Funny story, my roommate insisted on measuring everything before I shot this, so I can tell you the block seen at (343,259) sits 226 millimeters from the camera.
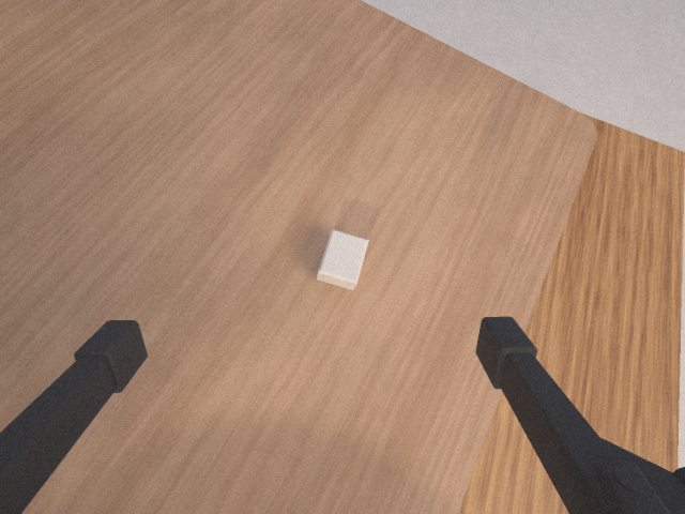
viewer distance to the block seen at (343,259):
226 millimeters
